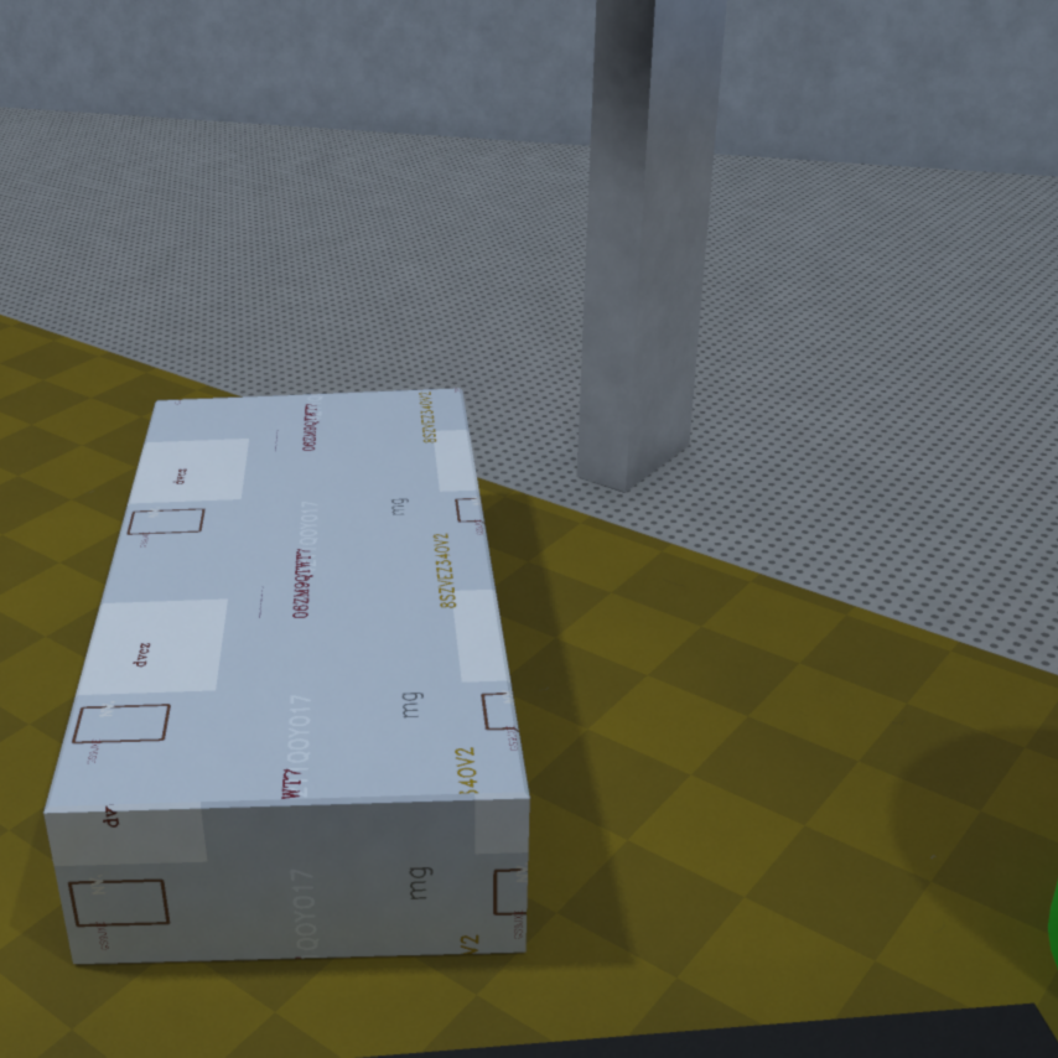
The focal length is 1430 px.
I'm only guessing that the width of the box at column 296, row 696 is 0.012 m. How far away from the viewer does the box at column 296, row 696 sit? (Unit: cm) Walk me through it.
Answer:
True size ≈ 8.5 cm
Opposite edges: (80, 681), (507, 670)
Apparent size = √((507 − 80)² + (681 − 670)²) = 427 px
Depth = focal length × true size / apparent size = 1430 × 8.5 / 427 = 28.5 cm
